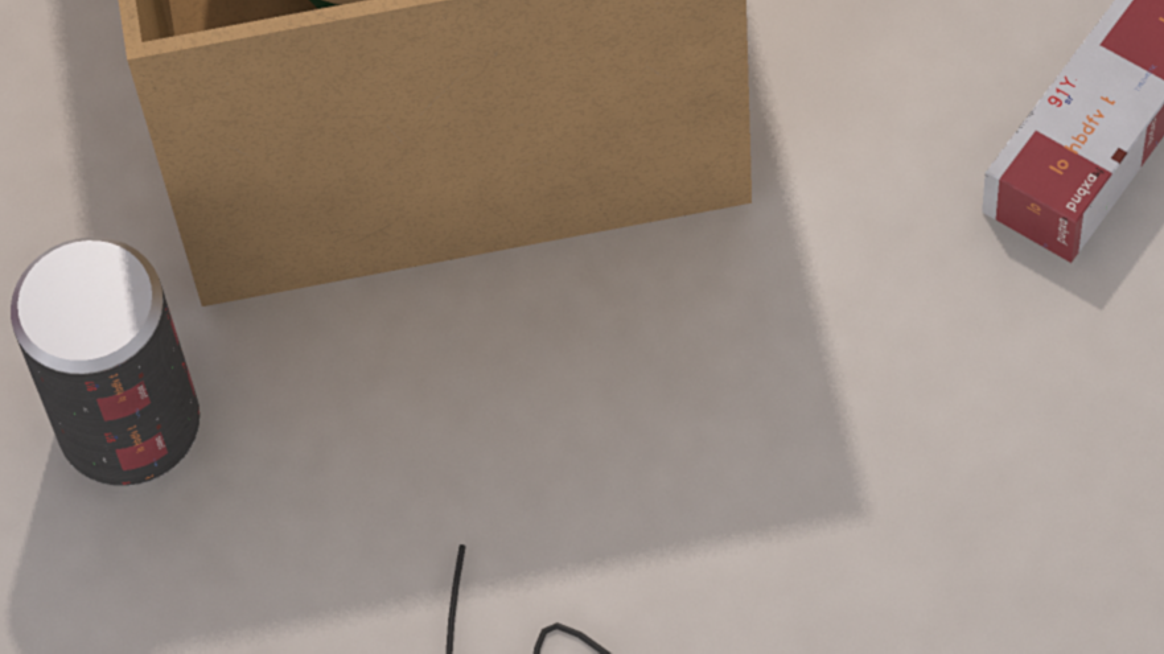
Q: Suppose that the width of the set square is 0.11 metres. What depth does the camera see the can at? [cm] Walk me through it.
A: Physical size ≈ 6.4 cm
Edges: (36, 385), (177, 338)
Size in the image = √((177 − 36)² + (385 − 338)²) = 149 px
Focal length ≈ 3770 px
Distance from the camera = focal length × physical size ÷ size in the image = 3770 × 6.4 ÷ 149 = 161.9 cm
